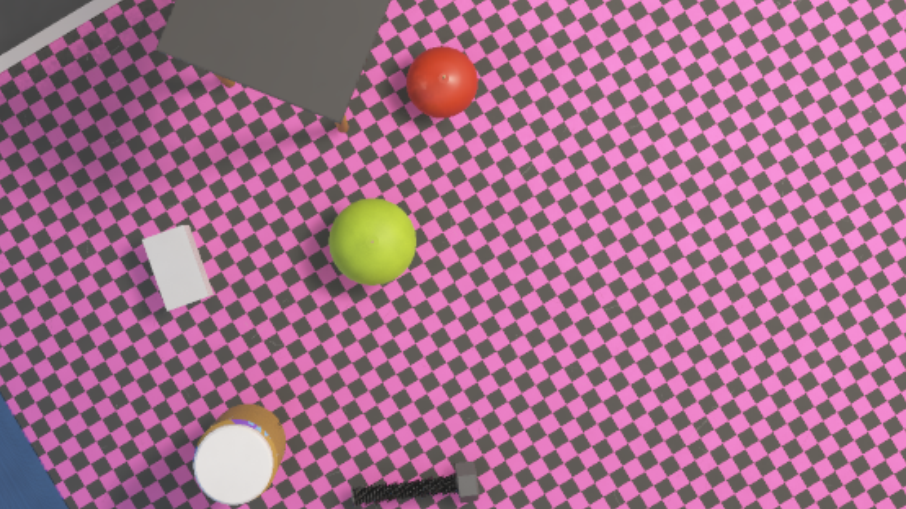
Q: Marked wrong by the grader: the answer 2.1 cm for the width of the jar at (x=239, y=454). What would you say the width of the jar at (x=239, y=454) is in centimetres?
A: 6.7
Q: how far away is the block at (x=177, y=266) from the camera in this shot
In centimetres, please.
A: 109.5
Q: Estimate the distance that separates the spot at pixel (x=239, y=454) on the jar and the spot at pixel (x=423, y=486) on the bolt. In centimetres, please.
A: 18.8
